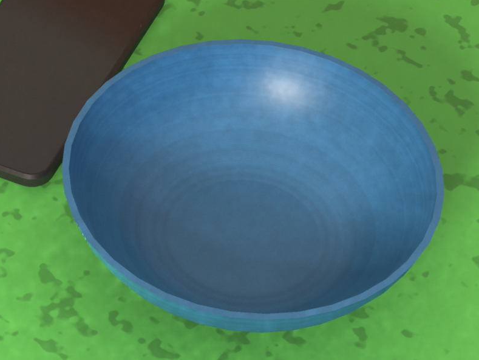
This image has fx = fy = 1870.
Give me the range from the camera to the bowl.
849 millimeters

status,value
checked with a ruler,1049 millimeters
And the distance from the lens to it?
1049 millimeters

